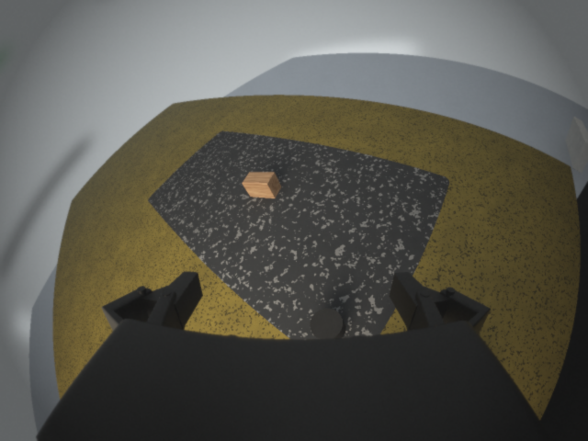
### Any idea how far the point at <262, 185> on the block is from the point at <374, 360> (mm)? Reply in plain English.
About 293 mm apart.

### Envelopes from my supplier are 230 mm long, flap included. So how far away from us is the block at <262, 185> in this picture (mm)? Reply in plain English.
Around 318 mm.

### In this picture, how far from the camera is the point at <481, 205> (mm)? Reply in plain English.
218 mm, roughly.

